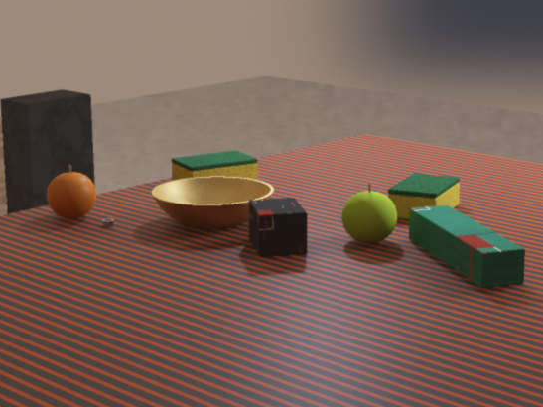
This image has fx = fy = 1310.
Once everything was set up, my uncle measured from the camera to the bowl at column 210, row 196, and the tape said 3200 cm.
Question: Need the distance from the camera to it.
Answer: 3200 cm can't be right. It looks like about 162 cm.

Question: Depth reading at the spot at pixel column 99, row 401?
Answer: around 104 cm

